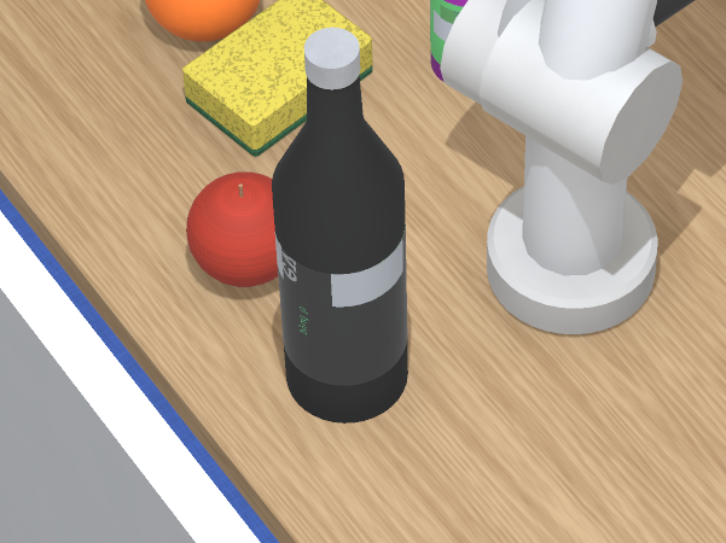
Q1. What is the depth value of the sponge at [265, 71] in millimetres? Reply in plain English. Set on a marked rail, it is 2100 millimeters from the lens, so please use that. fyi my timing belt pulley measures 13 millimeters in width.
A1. The sponge at [265, 71] is at a depth of 2100 millimeters.

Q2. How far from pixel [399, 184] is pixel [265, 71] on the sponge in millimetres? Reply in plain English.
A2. The direct distance between pixel [265, 71] on the sponge and pixel [399, 184] works out to 320 millimeters.

